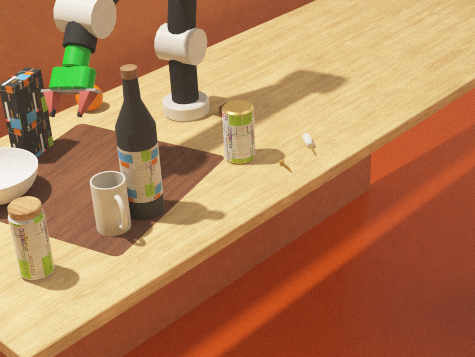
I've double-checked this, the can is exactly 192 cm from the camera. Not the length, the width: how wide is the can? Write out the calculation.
Distance: about 192.0 cm (your figure)
Opposite edges: (223, 133), (254, 131)
Apparent span = sqrt((254 - 223)^2 + (133 - 131)^2) = 31 px
Focal length: about 880 px
Real span = distance * apparent span / focal length = 192.0 * 31 / 880 = 6.8 cm
